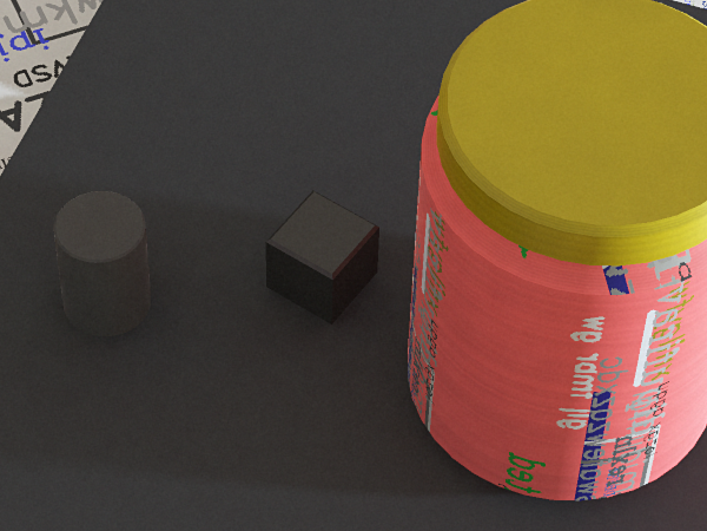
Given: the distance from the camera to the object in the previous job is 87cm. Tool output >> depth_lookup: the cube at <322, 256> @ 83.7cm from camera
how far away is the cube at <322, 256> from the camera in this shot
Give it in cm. 83.7
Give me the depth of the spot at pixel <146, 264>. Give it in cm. 83.7
